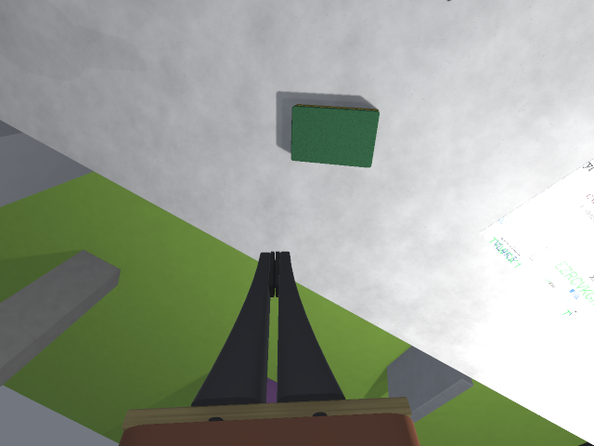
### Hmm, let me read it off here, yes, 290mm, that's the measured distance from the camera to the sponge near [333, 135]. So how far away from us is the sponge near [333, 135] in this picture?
290mm

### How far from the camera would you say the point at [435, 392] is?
1042mm

